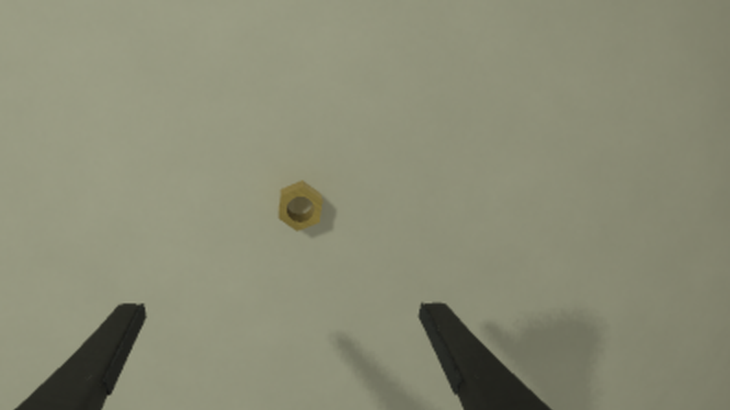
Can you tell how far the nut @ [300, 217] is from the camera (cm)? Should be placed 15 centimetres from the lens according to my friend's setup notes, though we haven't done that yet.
About 16.1 centimetres.
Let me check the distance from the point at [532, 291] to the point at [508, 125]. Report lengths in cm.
Just about 9 centimetres.
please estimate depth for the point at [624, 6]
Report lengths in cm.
It's about 16.2 centimetres away.
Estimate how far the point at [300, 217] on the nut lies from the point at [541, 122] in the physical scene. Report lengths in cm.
Roughly 11.4 centimetres.
